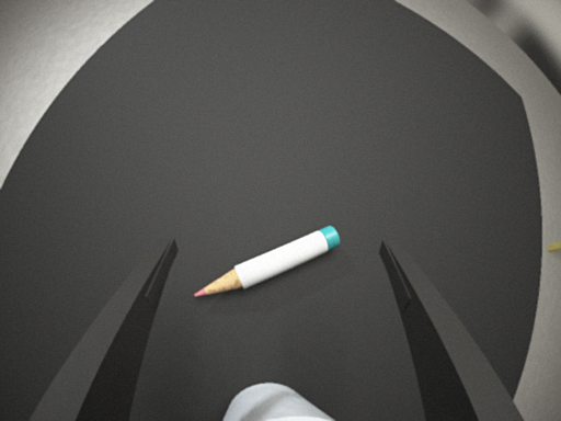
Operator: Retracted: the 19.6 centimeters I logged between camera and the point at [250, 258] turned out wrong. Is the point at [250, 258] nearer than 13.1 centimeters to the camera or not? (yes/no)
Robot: No
